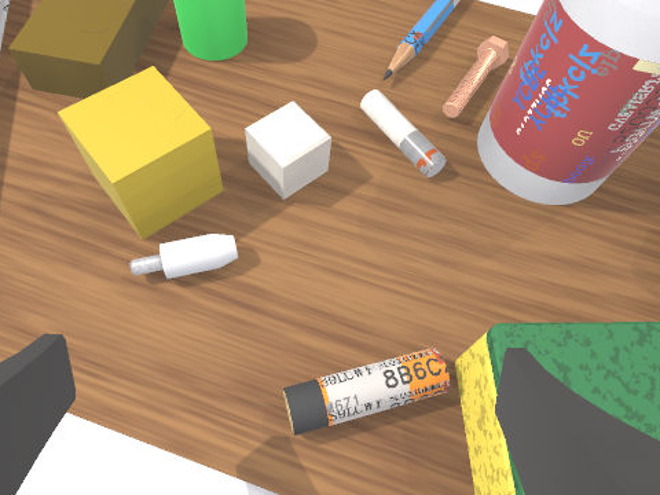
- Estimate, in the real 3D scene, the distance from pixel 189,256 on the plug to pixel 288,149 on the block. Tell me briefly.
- roughly 0.051 metres
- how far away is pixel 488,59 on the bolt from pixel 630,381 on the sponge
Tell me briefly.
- 0.152 metres
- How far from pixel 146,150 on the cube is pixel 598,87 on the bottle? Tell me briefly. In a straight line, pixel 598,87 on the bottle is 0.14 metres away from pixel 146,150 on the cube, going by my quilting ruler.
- Straight line: 0.14 metres.
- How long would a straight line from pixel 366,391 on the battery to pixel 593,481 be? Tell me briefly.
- 0.083 metres
